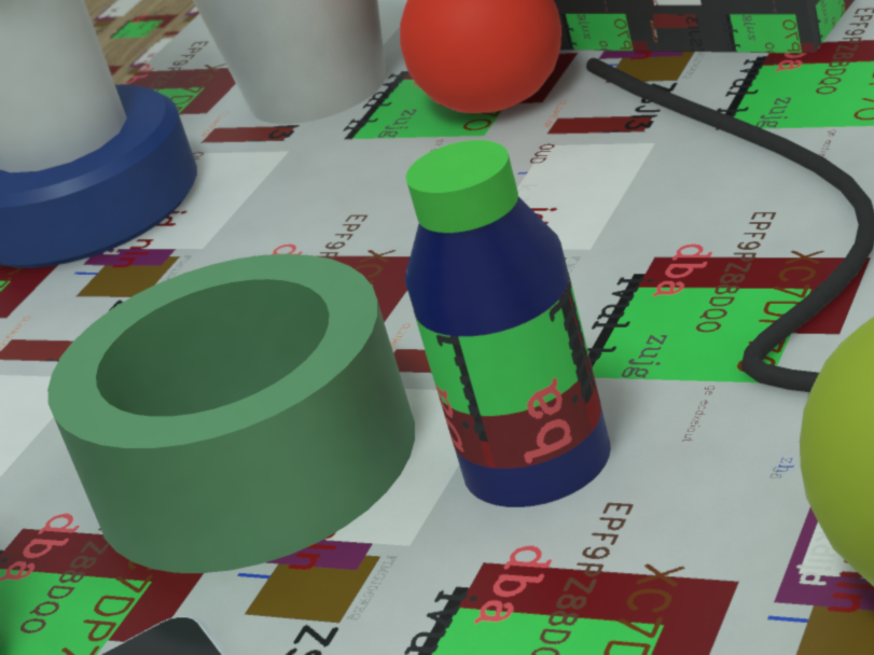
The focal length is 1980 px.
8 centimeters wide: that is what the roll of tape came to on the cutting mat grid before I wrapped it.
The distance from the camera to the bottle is 44 centimeters.
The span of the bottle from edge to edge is 4 centimeters.
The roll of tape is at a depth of 45 centimeters.
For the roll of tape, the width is 8 centimeters.
